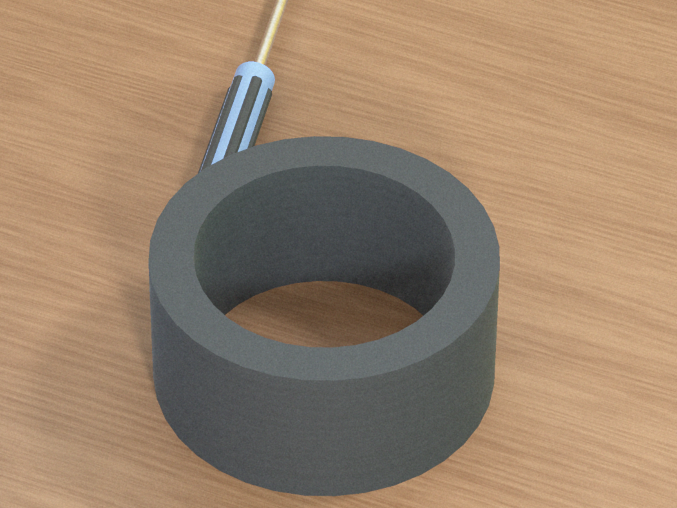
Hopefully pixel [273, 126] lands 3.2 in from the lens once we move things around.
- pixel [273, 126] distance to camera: 47.8 in
